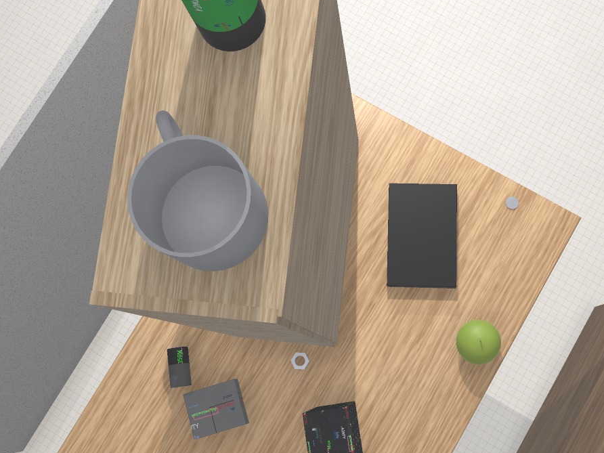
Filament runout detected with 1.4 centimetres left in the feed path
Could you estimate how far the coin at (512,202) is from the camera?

125.3 centimetres.

